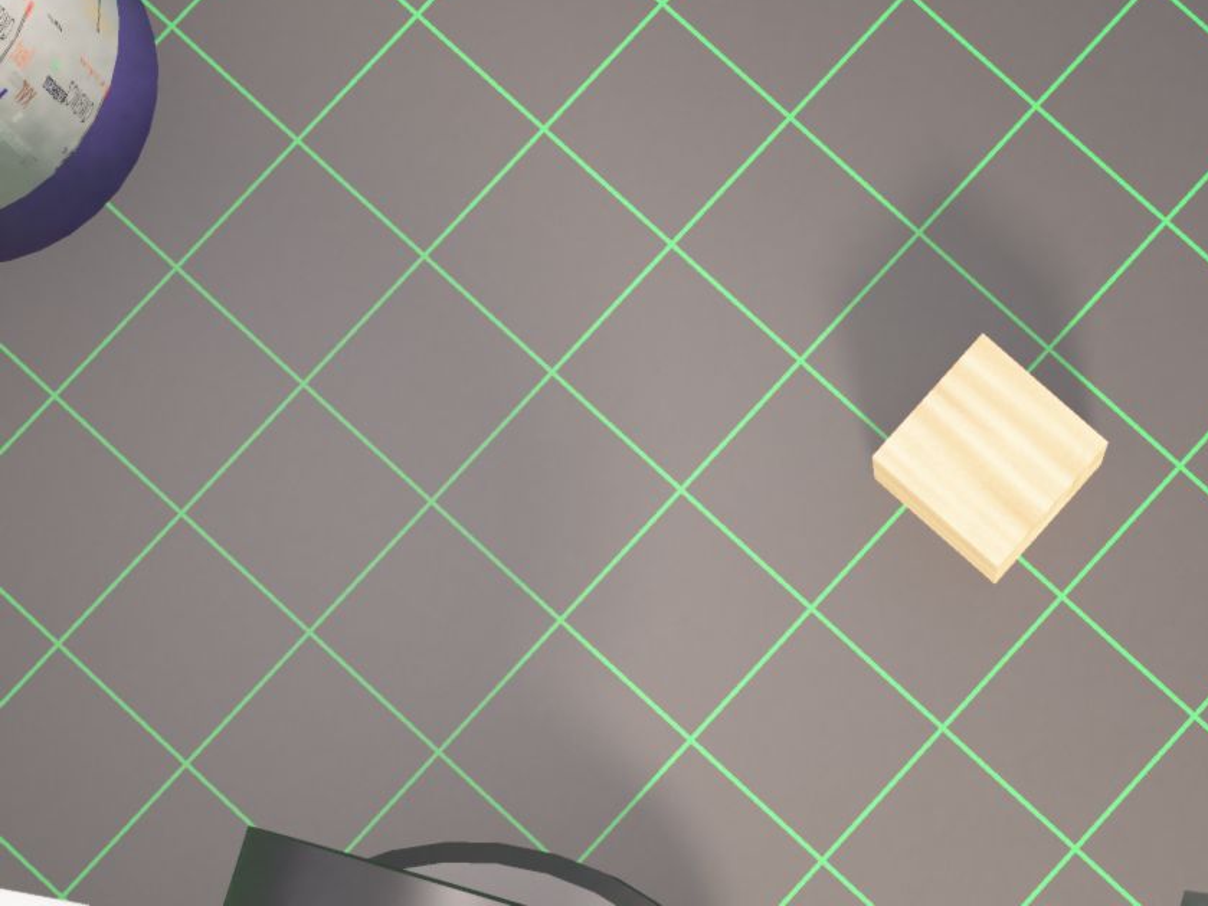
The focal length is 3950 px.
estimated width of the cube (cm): 3
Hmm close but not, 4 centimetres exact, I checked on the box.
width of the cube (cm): 4
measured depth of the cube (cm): 91
